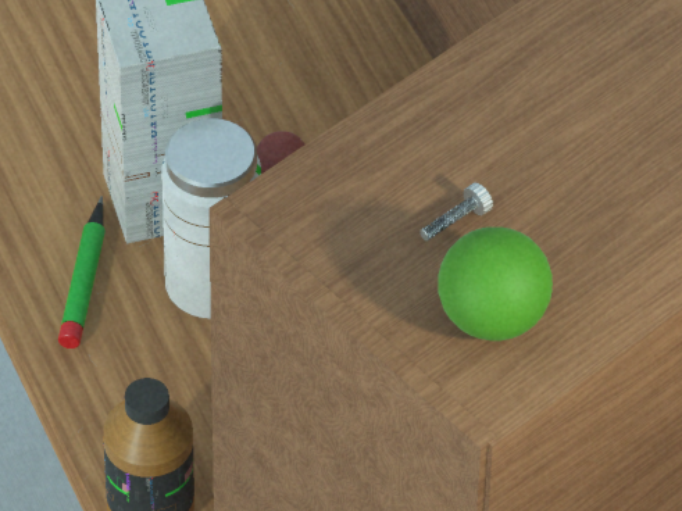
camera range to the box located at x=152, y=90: 10 feet.
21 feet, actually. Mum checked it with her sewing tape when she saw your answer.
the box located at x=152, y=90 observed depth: 21 feet.
